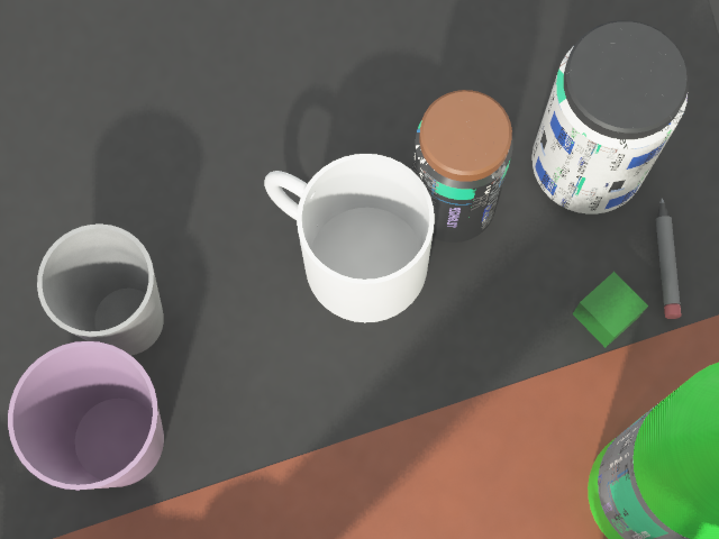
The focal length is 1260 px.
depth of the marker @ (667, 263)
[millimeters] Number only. 886
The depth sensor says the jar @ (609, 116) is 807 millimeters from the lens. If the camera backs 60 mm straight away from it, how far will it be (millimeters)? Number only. 867
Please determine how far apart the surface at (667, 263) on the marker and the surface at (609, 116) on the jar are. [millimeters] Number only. 172
